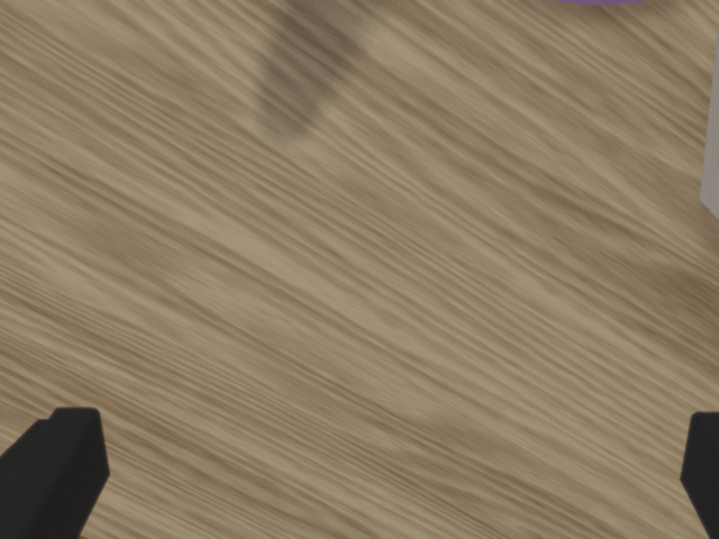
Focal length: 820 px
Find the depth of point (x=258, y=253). 204 millimetres
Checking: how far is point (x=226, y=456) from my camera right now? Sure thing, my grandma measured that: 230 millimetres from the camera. 230 millimetres
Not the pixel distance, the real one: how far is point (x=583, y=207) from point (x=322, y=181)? 63 millimetres
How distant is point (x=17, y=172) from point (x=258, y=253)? 60 millimetres
